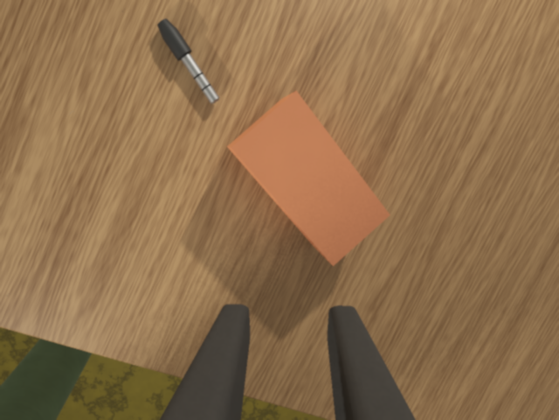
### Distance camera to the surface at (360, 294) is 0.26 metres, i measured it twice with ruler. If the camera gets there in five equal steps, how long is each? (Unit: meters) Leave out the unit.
0.052

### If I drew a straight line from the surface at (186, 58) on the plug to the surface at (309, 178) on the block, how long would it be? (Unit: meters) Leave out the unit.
0.097

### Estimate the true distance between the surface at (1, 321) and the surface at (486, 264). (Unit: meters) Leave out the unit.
0.34

